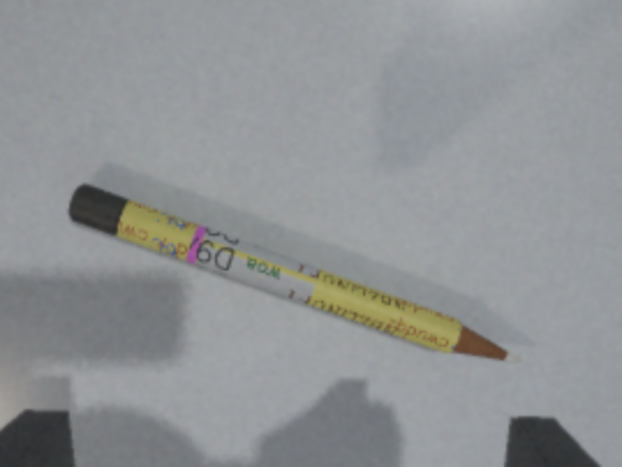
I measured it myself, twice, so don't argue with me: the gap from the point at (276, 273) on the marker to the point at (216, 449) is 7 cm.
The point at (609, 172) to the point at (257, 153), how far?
Approx. 11 cm
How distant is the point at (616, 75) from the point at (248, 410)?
Approx. 15 cm
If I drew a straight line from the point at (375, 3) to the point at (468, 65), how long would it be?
Approx. 3 cm
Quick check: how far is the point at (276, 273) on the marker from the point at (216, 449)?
7 cm
